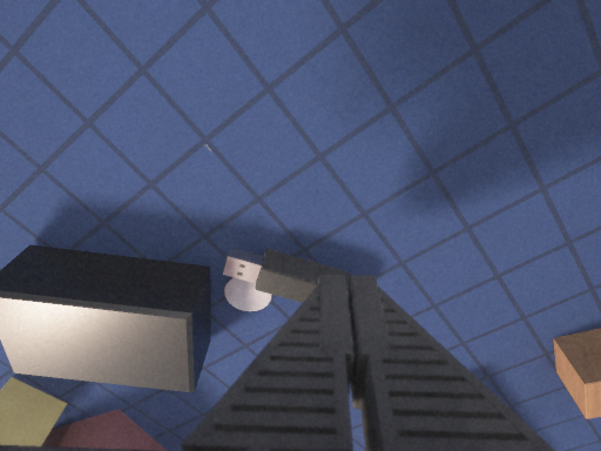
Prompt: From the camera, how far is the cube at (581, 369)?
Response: 0.138 m.

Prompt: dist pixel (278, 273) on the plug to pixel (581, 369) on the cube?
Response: 0.115 m.

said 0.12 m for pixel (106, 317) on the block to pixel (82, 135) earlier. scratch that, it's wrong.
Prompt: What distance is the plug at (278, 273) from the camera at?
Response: 0.126 m.

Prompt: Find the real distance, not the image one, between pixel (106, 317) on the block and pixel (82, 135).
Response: 0.056 m.

